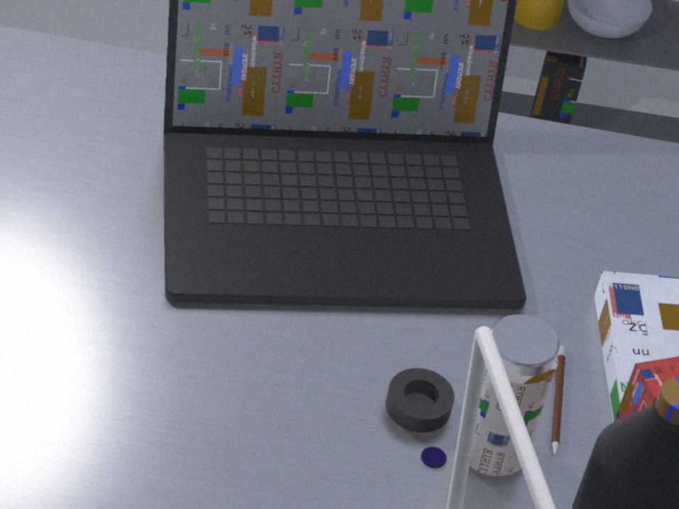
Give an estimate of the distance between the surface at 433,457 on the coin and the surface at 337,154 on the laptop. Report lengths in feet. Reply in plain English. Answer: Straight-line distance, the surface at 433,457 on the coin to the surface at 337,154 on the laptop: 1.3 feet.
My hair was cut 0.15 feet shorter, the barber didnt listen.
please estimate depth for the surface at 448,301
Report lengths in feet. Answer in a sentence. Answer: Measured from the camera, the surface at 448,301 is 5.2 feet away.
